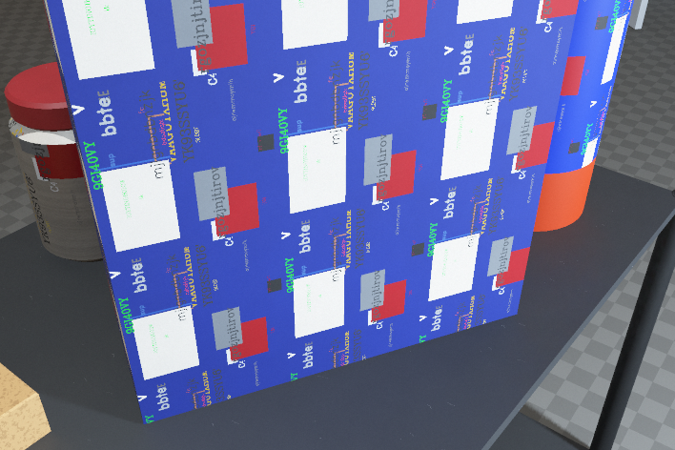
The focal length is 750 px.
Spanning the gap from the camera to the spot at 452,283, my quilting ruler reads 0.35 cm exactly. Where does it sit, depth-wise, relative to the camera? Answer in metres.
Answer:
That 0.35 cm doesn't fit this picture. I'd estimate 0.354 m.
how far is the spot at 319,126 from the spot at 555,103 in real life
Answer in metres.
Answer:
0.107 m
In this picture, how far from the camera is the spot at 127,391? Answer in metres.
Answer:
0.343 m
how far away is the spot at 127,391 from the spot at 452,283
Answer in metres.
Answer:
0.159 m
